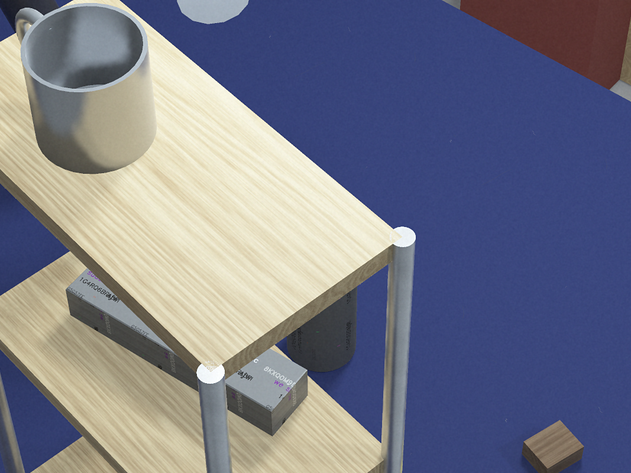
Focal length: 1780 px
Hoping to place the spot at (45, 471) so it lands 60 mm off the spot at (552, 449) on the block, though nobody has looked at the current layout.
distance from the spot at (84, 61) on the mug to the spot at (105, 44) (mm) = 22
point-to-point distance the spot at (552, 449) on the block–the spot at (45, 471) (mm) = 457
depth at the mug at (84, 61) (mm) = 1180
